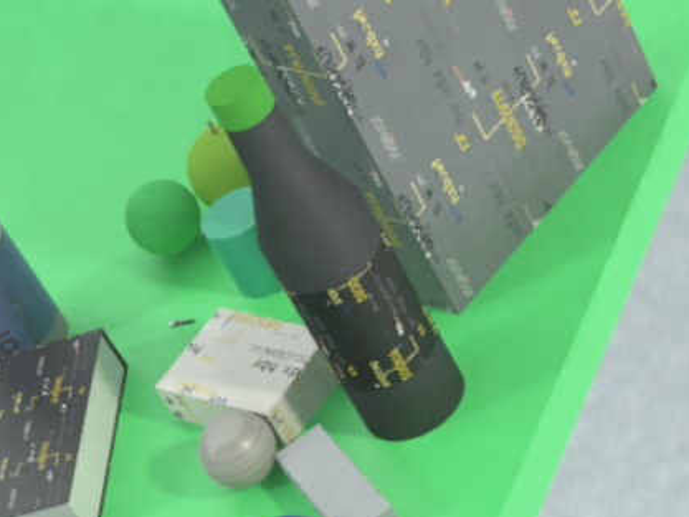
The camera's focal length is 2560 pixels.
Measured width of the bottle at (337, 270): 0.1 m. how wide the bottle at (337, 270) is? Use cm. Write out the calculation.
True size ≈ 10.0 cm (as stated)
No estimate is needed, so the answer is 10.0 cm.
